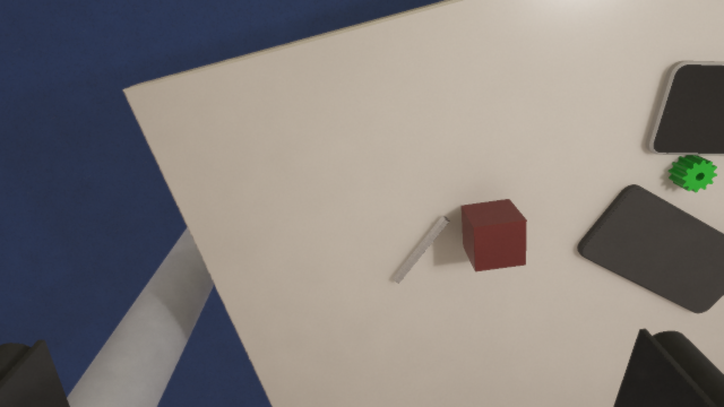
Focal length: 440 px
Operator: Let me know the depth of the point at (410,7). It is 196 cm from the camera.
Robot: 196 cm.
